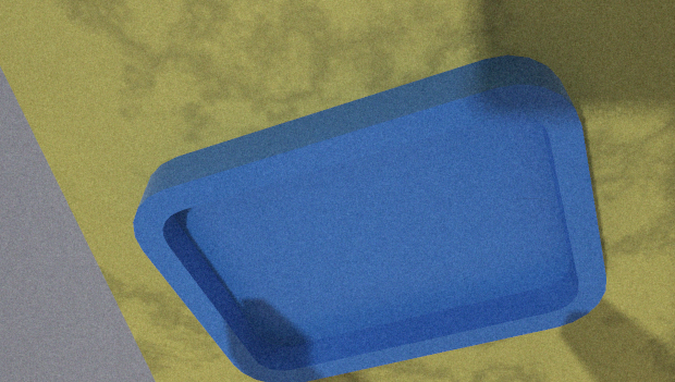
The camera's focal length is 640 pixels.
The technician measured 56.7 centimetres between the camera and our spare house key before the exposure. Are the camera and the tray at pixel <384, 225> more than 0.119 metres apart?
yes

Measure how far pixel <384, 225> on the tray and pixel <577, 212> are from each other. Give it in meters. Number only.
0.04

